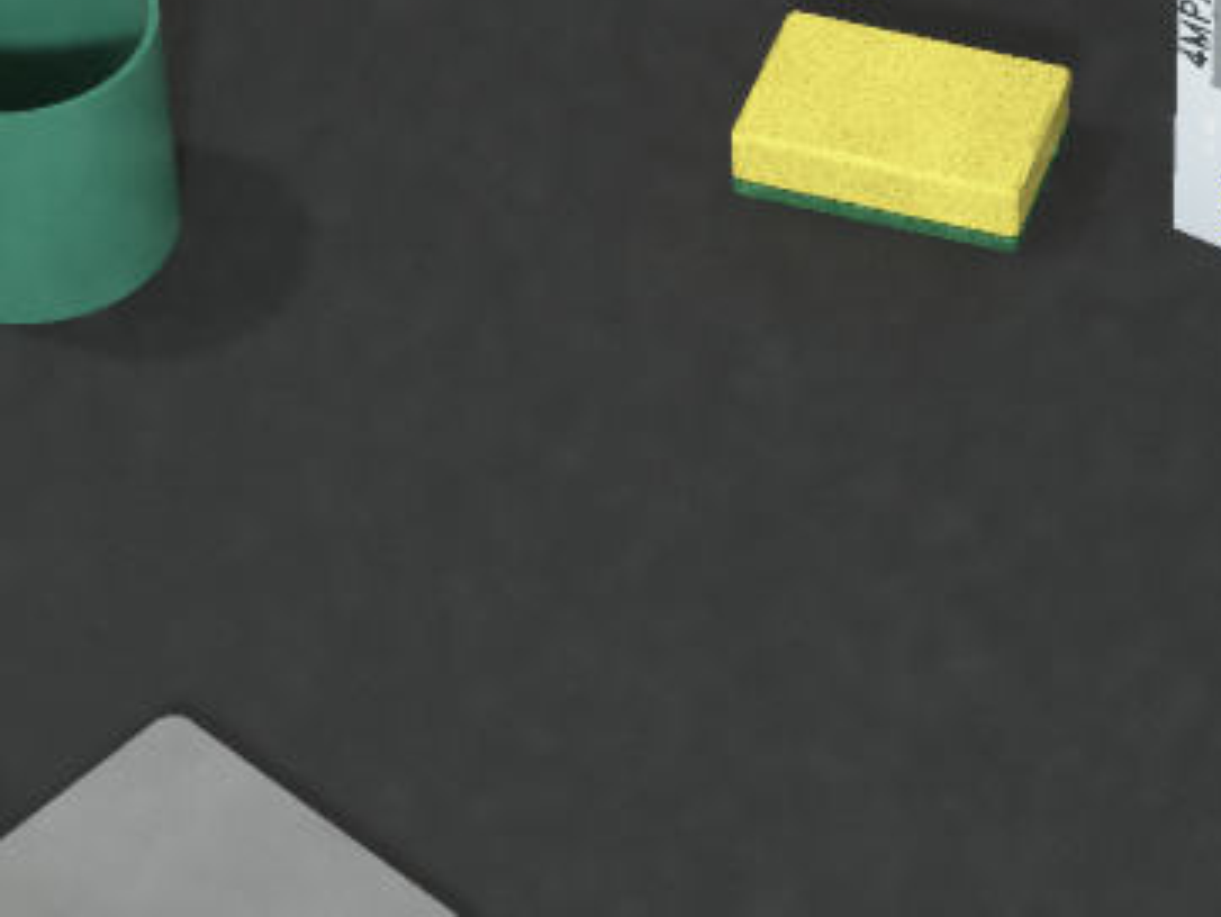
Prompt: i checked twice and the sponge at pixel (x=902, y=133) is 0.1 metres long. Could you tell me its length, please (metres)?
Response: 0.1

